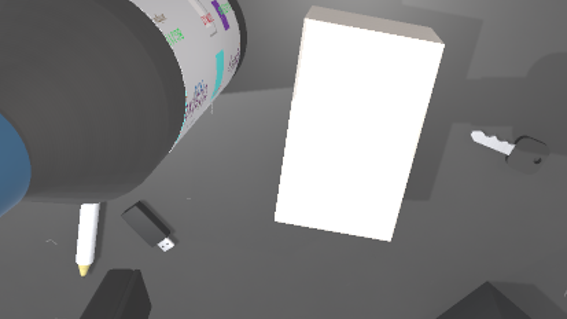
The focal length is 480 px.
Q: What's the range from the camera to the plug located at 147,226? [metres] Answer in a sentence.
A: It's roughly 0.284 m from the lens.
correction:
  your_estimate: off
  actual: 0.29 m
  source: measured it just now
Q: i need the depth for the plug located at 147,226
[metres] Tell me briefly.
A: 0.29 m, going by the figure you gave.
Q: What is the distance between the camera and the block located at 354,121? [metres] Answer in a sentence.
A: The camera is 0.208 m from the block located at 354,121.
